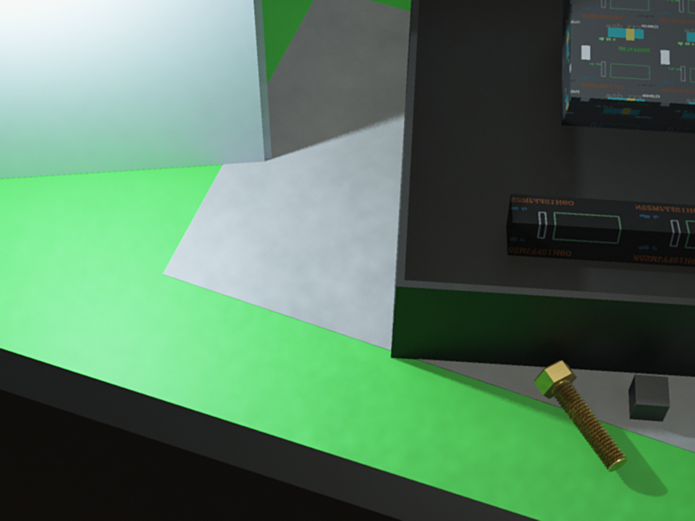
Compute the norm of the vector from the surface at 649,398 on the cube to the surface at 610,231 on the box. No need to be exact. Estimated: 16 centimeters.
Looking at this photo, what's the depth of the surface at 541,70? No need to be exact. Close to 134 centimeters.
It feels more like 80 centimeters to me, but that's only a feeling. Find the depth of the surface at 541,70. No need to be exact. Estimated at 134 centimeters.
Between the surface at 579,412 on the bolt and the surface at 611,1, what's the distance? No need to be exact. Just about 43 centimeters.
